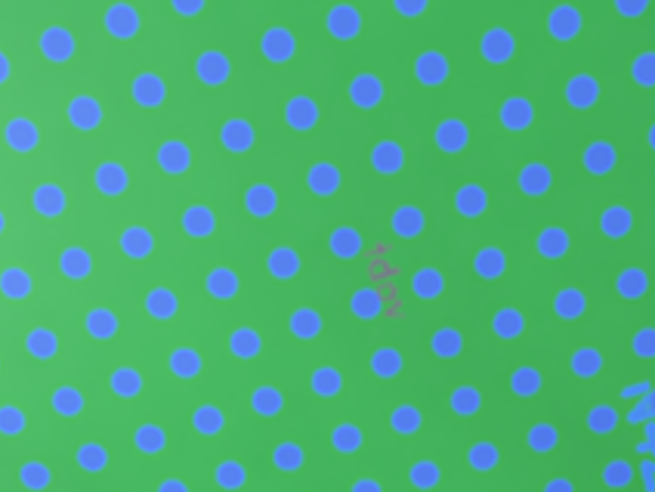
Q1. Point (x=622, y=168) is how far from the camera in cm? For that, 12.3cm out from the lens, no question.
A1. 12.3cm.

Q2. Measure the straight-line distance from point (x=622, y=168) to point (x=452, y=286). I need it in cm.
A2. 3.2cm

